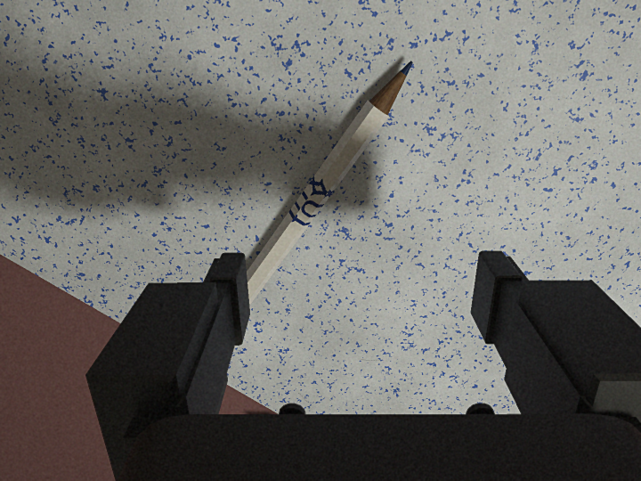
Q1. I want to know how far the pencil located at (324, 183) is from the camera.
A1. Approx. 19.9 cm

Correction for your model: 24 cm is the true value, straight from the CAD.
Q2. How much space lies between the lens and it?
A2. 24 cm

